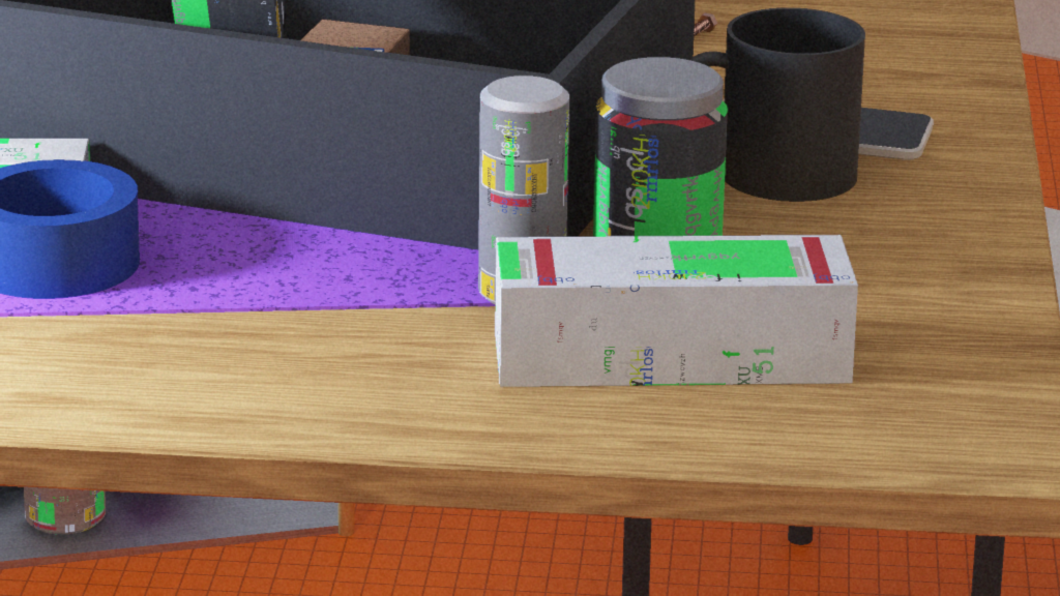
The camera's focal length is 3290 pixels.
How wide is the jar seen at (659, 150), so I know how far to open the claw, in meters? 0.08 m
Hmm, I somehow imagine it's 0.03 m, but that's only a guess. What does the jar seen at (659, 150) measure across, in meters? 0.08 m
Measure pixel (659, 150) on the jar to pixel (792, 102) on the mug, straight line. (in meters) 0.16 m
